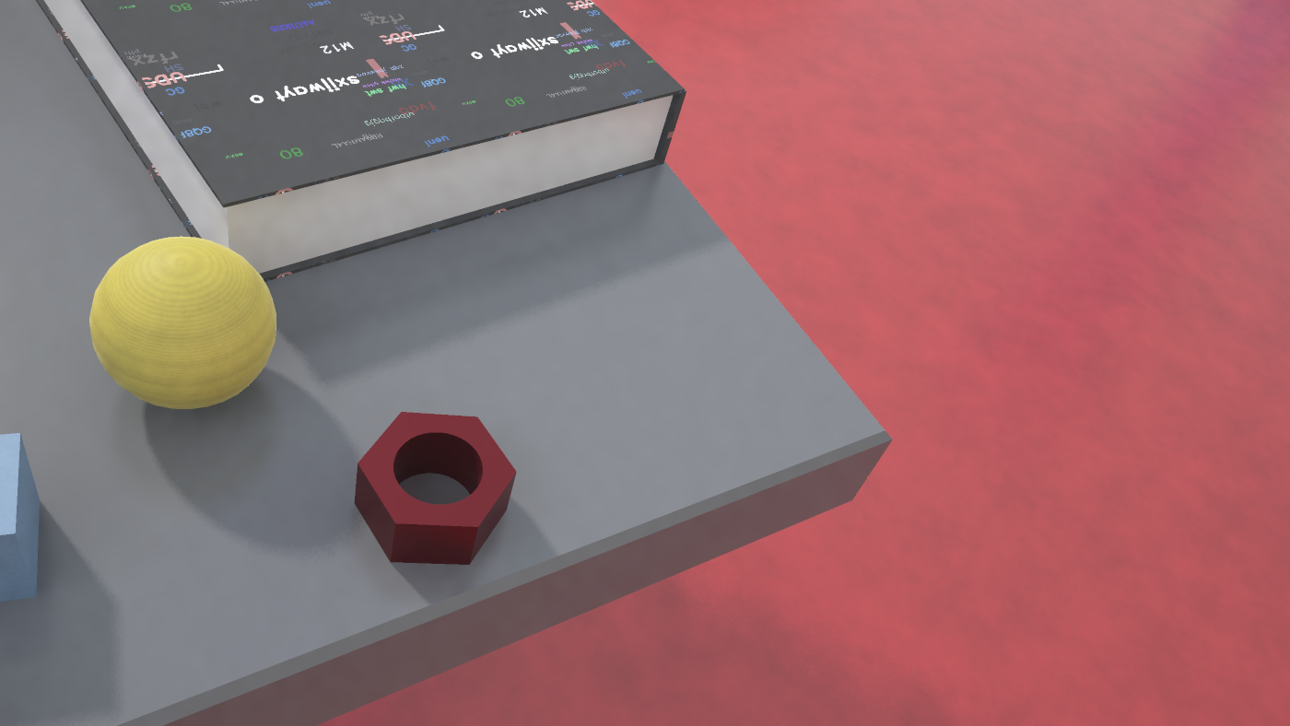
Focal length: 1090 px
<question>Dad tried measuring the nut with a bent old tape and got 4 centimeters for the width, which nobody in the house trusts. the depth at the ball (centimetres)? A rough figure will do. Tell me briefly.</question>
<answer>19 centimeters.</answer>
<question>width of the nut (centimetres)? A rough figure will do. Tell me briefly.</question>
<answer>It measures about 3 centimeters.</answer>
